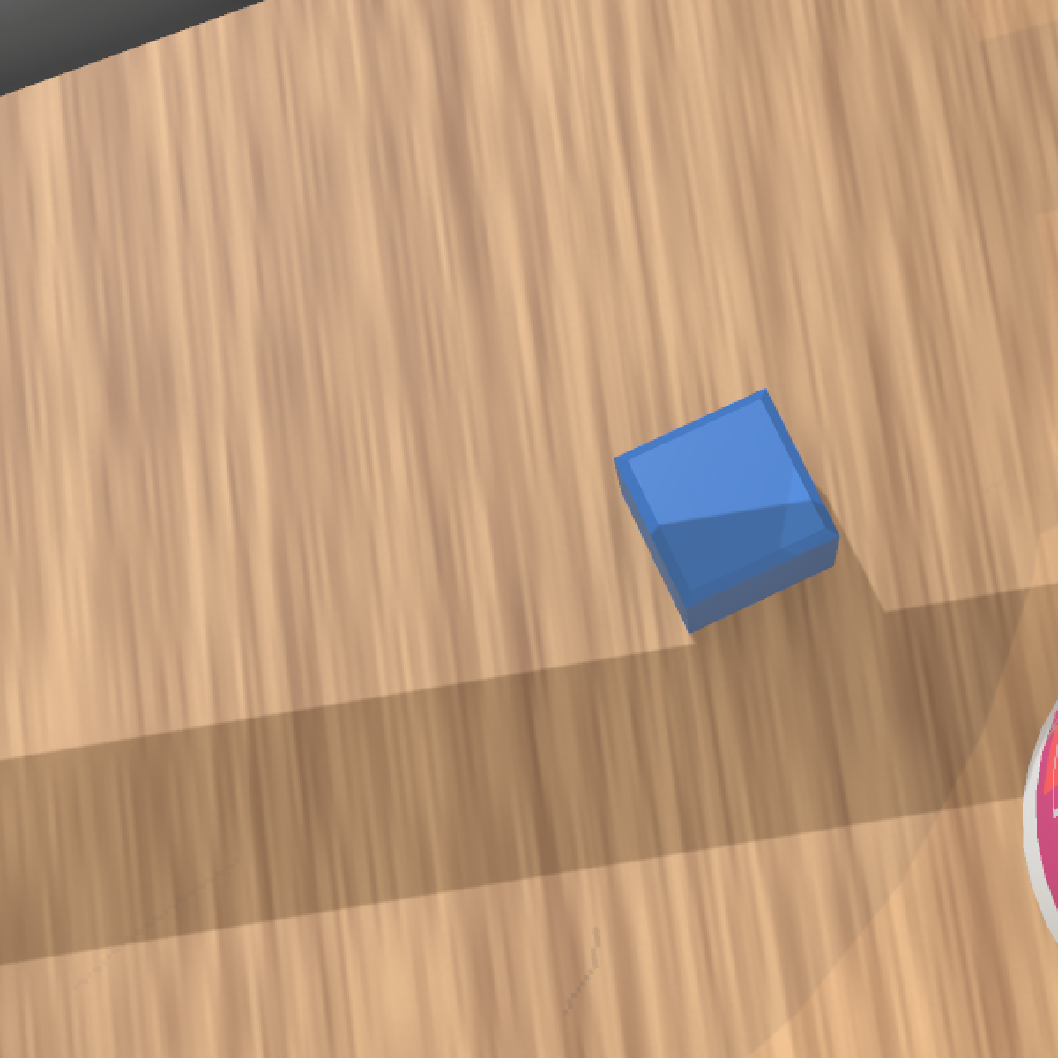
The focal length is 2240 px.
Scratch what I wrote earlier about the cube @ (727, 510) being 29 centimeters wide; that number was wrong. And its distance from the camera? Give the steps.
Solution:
Actual size ≈ 2.3 cm
Opposite edges: (647, 548), (807, 472)
Size in the image = √((807 − 647)² + (548 − 472)²) = 177 px
Distance = focal length × actual size / size in the image = 2240 × 2.3 / 177 = 29.1 cm
